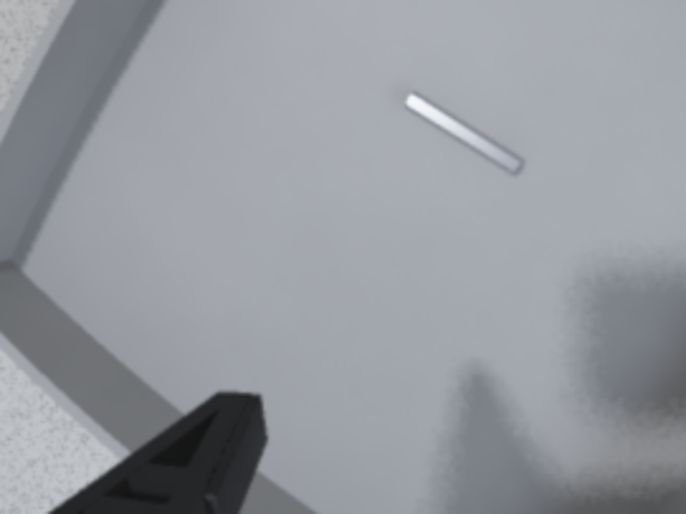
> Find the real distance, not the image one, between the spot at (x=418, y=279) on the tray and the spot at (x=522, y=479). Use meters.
0.072
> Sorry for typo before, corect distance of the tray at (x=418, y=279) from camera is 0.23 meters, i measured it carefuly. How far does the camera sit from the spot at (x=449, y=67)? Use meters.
0.217
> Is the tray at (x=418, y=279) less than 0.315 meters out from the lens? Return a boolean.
True
